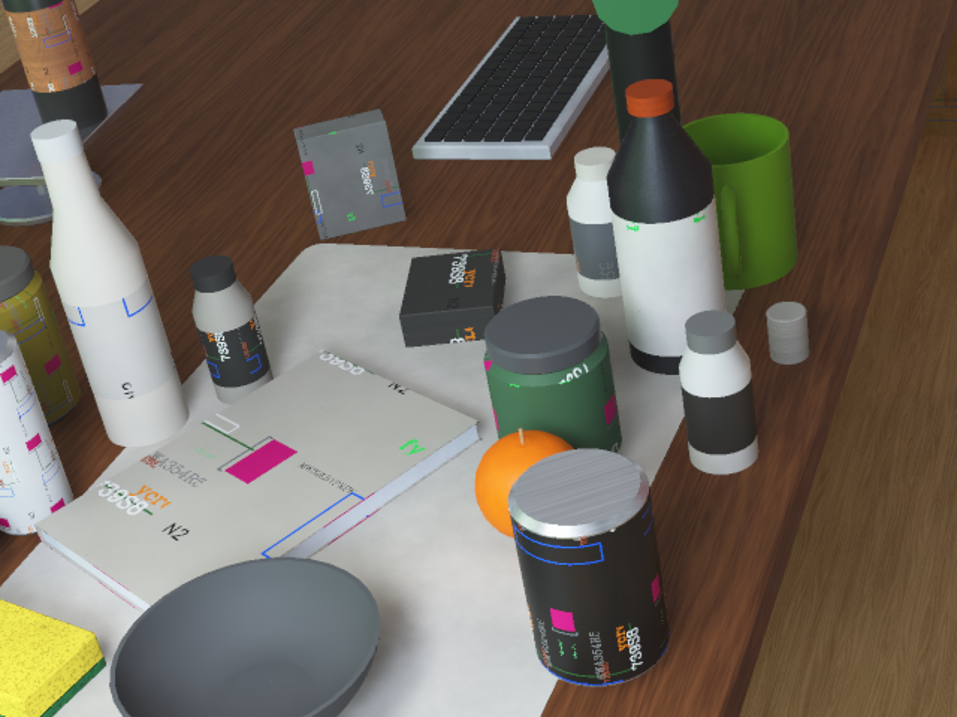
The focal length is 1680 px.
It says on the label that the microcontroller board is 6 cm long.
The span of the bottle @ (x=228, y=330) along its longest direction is 10.3 cm.
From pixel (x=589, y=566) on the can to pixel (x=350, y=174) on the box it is 60.9 cm.
